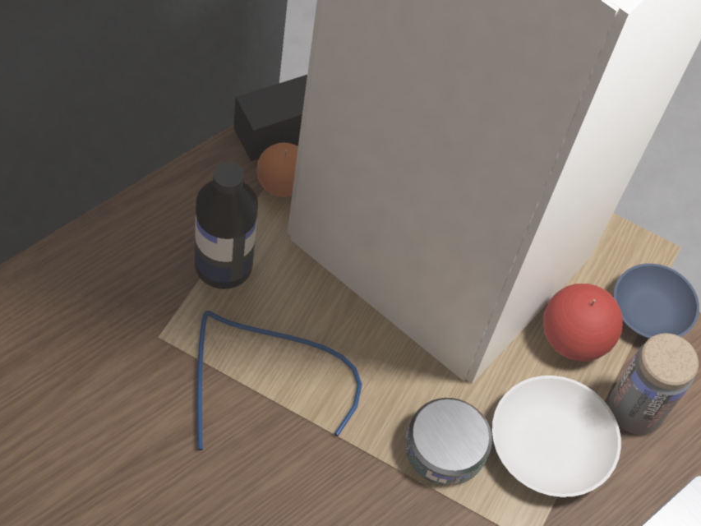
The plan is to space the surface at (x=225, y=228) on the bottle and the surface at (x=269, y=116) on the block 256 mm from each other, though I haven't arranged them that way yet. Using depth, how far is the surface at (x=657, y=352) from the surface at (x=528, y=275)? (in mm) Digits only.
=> 163
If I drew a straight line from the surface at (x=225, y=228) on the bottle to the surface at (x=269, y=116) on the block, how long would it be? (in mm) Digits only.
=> 202
